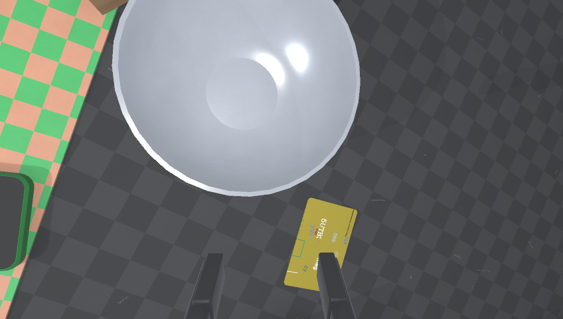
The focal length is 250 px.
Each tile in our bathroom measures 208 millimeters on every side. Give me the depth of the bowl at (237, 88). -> 214 millimeters
